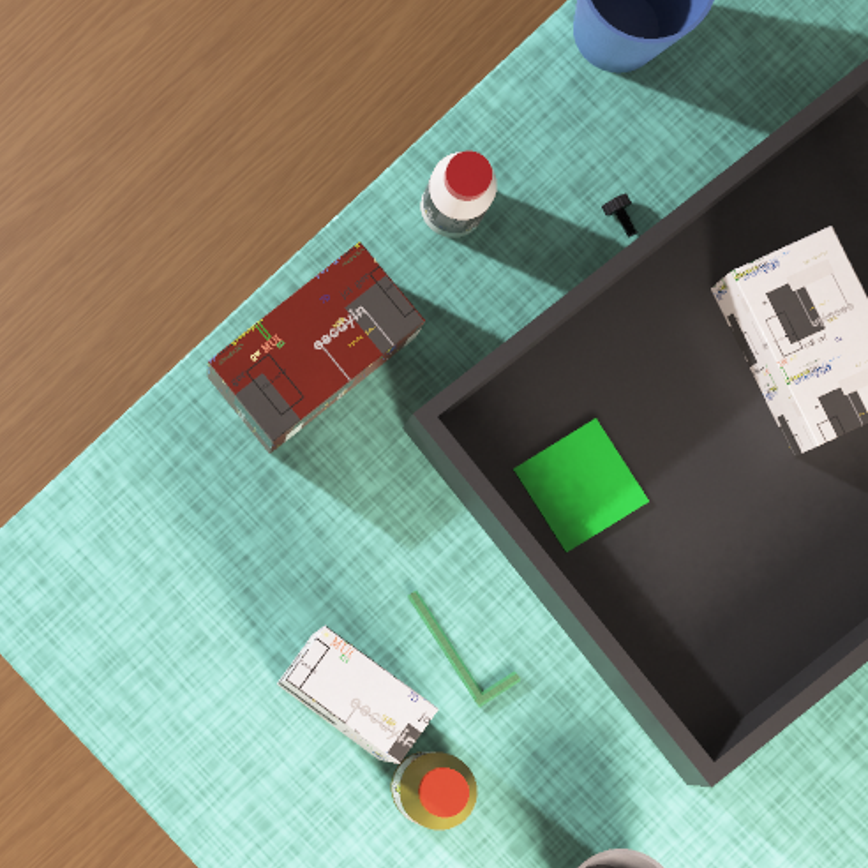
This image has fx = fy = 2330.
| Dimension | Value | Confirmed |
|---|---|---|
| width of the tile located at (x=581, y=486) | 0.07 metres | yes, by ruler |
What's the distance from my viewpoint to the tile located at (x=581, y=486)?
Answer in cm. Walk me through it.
Real size ≈ 7.0 cm (from the question)
Edge pixels: (539, 511), (621, 460)
Size in pixels = √((621 - 539)² + (511 - 460)²) = 97 px
Distance = focal length · real size / size in pixels = 2330 · 7.0 / 97 = 168.1 cm
